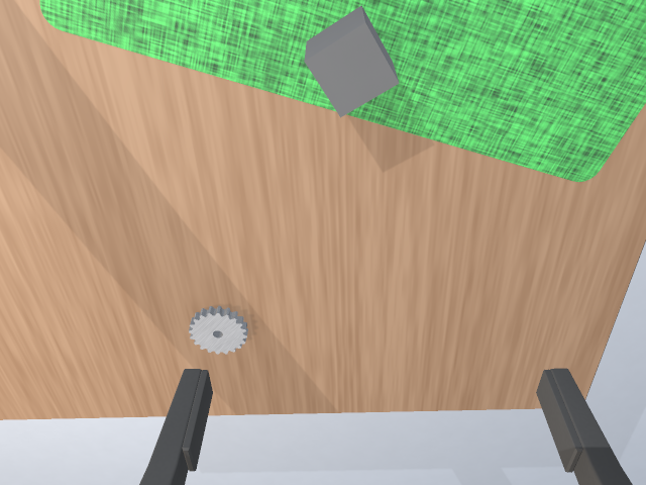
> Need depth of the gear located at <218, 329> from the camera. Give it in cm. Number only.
48.6
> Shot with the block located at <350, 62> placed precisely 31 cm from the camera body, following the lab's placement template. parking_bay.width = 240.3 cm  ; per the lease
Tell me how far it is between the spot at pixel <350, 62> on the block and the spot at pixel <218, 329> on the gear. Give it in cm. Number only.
27.1
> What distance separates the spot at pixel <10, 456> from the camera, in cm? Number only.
213.8
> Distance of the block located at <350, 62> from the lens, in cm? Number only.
31
